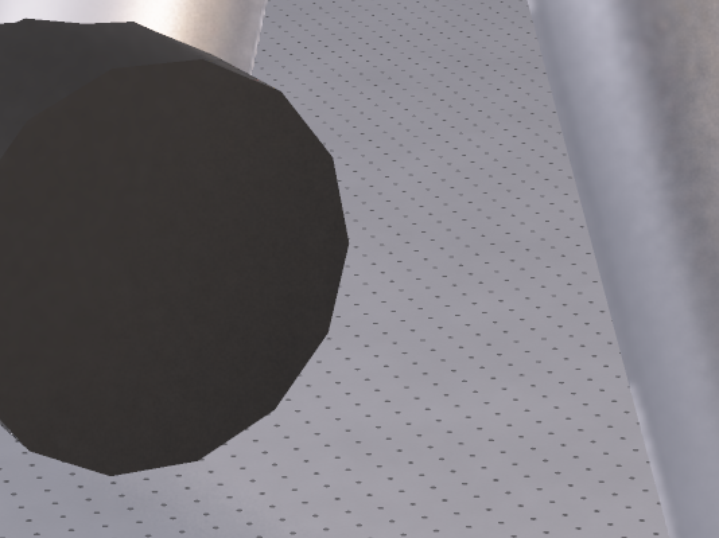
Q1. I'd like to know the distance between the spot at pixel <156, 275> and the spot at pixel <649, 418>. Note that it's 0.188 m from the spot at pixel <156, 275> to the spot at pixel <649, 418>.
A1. 0.188 m

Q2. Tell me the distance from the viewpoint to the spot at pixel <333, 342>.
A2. about 0.948 m

